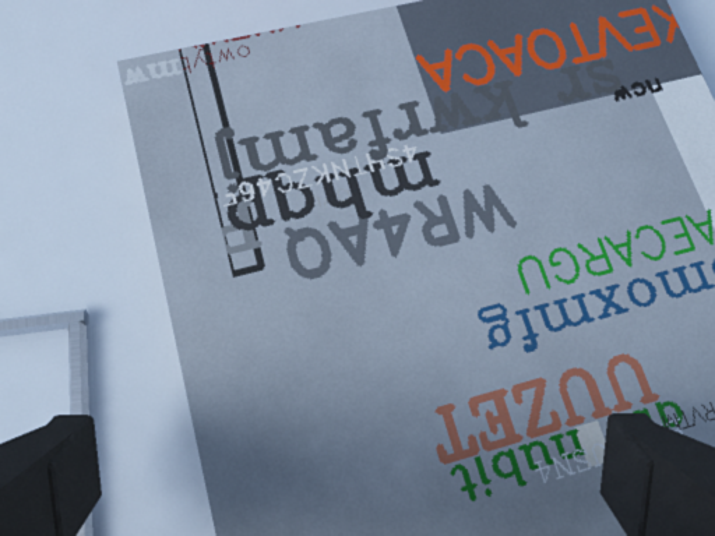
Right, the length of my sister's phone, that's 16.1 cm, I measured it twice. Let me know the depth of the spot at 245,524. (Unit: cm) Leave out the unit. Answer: 14.6
